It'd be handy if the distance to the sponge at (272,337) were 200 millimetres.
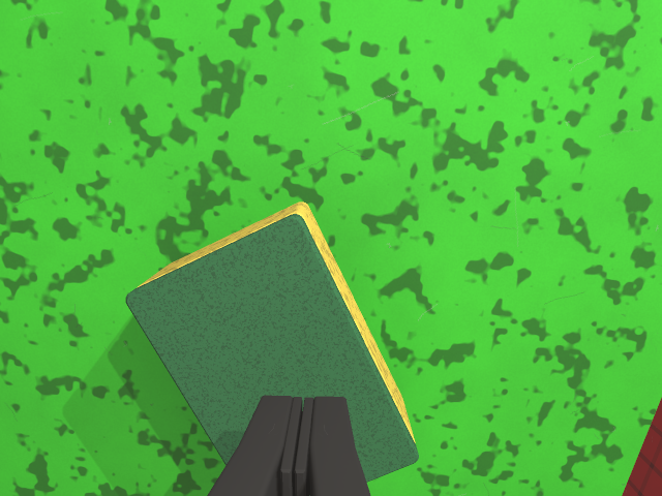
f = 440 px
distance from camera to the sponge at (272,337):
143 millimetres.
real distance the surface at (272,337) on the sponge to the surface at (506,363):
105 millimetres.
